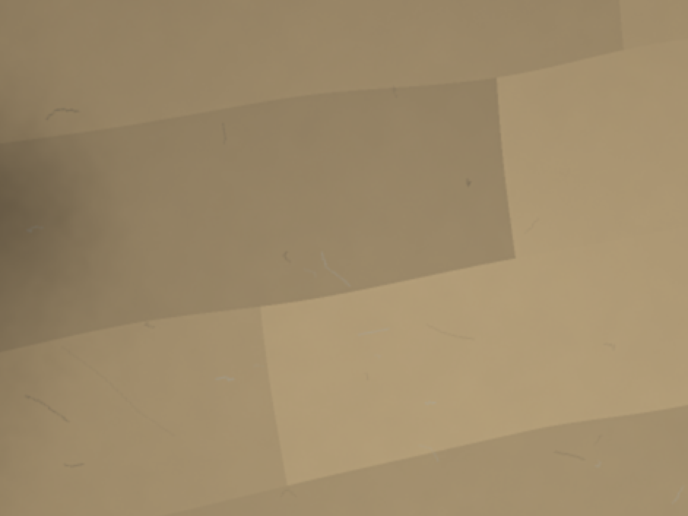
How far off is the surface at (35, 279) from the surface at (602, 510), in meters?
0.17
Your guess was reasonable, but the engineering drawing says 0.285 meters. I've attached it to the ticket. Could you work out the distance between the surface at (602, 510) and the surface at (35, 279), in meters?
0.285
